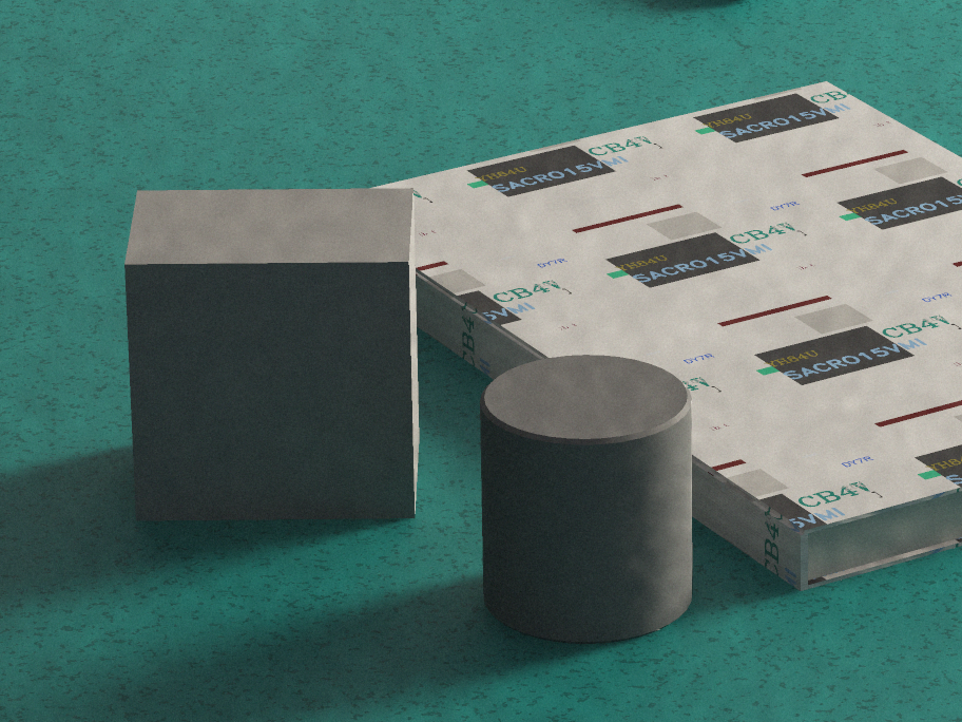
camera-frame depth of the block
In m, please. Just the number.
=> 1.36
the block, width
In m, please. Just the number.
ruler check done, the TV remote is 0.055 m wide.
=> 0.07
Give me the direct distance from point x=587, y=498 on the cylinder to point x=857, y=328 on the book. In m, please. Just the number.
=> 0.15
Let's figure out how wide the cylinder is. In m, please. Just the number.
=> 0.05
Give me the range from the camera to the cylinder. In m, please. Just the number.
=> 1.31
